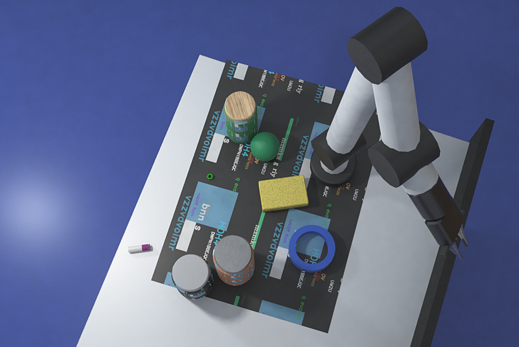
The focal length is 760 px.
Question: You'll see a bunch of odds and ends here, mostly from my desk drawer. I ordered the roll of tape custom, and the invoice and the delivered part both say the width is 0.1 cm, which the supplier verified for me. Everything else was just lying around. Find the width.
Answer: About 0.1m, going by the photo. Is 0.1 cm a typo?

